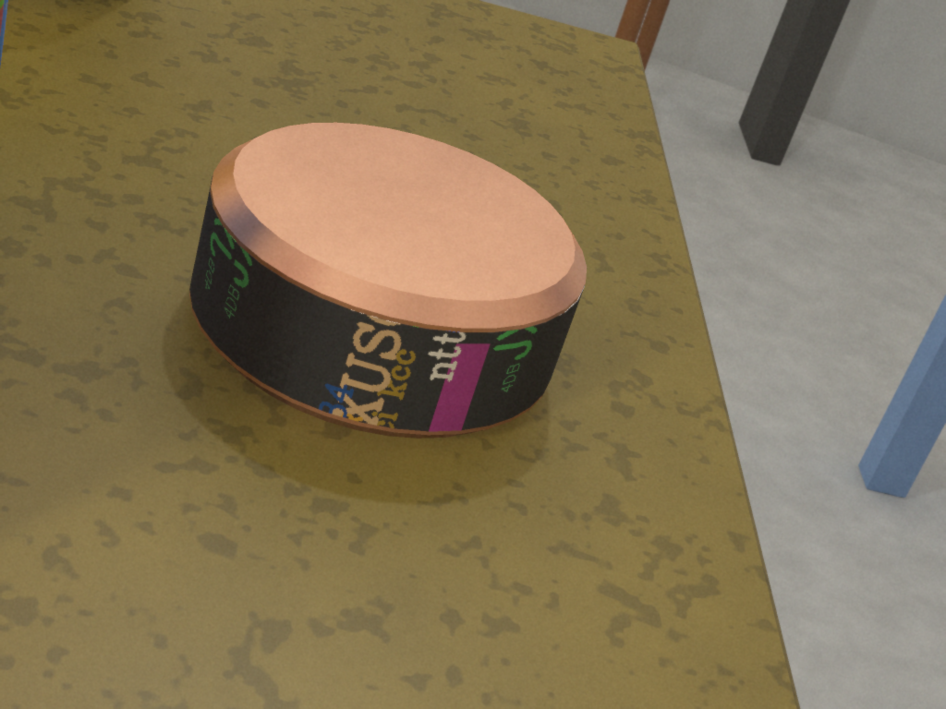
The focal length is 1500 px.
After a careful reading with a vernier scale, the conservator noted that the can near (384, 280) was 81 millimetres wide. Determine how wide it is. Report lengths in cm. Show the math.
Real size = 8.1 cm, as given
No estimate is needed, so the answer is 8.1 cm.
